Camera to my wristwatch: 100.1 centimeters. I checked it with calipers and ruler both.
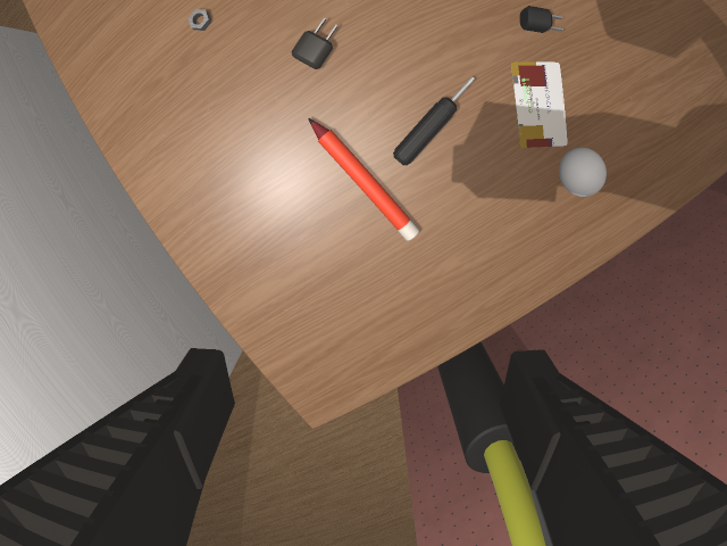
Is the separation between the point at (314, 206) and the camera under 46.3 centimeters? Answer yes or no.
yes

